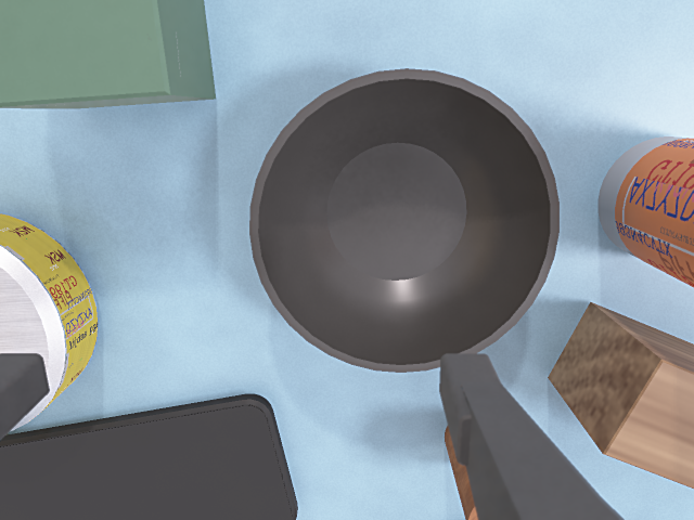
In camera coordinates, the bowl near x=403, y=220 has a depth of 8.4 in.
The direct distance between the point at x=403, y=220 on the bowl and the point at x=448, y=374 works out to 4.3 in.
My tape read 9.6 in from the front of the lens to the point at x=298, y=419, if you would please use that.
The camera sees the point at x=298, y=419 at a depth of 9.6 in.
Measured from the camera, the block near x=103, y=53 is 6 in away.
